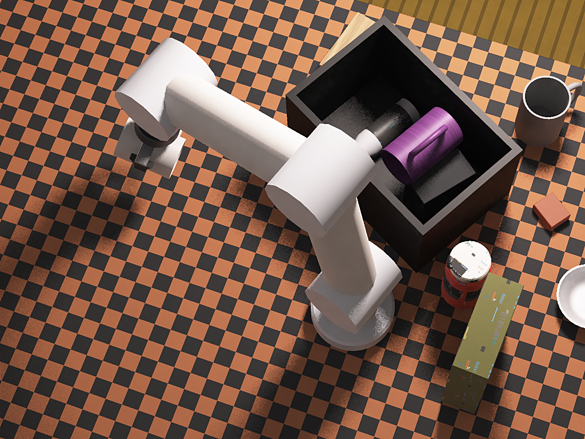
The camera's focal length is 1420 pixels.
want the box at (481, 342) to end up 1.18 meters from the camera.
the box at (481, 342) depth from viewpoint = 1.95 meters
